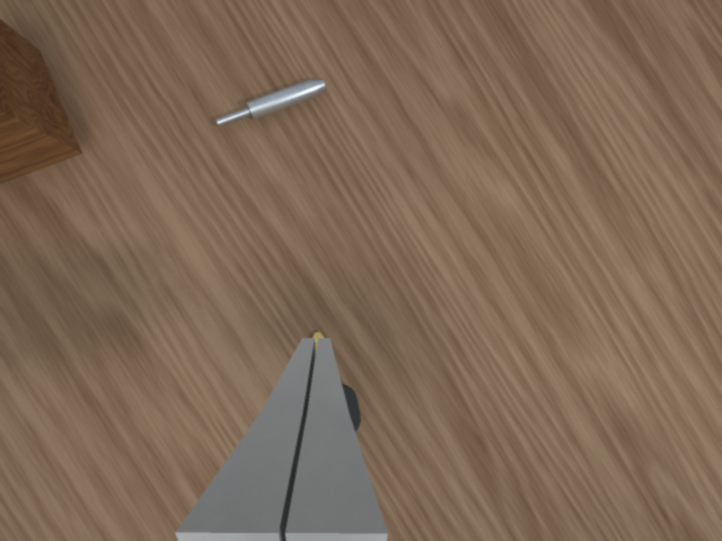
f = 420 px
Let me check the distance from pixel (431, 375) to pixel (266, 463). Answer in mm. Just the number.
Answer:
155
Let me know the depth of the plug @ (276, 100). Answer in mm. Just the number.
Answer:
212
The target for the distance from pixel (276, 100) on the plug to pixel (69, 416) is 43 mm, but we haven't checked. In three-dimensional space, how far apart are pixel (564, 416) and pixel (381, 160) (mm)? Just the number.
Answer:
167
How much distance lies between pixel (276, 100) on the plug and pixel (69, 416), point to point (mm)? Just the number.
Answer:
187
